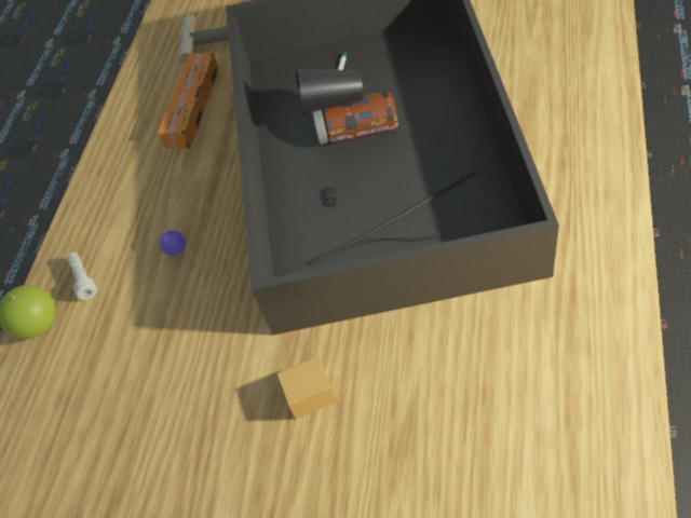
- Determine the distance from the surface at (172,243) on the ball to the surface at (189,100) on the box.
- Approx. 30.4 centimeters
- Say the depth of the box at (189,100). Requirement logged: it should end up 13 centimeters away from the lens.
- Approx. 135.1 centimeters
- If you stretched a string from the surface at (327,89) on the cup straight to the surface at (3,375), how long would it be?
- Approx. 63.8 centimeters
